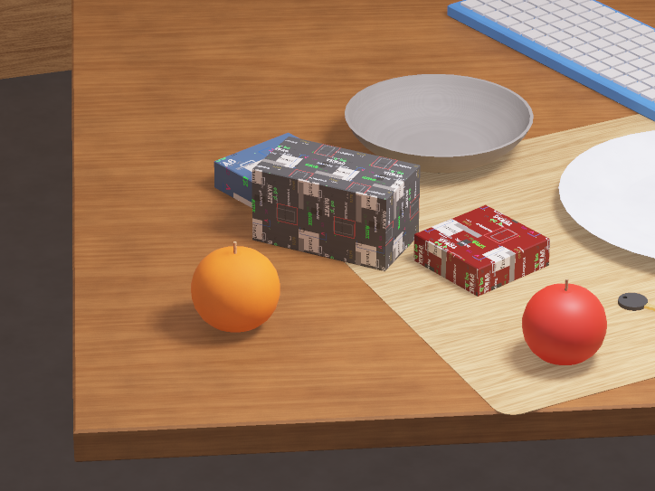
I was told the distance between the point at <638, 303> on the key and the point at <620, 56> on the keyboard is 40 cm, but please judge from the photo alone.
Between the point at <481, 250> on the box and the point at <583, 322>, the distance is 17 cm.
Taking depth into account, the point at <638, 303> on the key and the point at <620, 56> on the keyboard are 46 cm apart.
